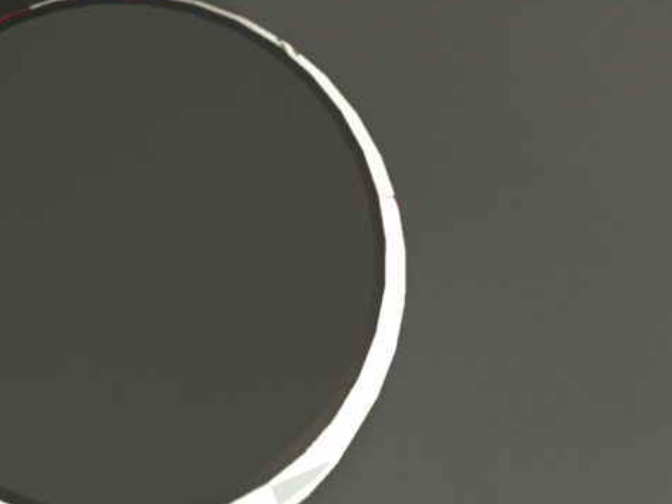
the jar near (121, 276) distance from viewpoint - 57.3 centimetres.
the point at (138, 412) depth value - 57.1 centimetres.
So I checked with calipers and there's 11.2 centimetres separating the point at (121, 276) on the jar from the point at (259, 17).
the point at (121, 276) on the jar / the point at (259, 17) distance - 11.2 centimetres.
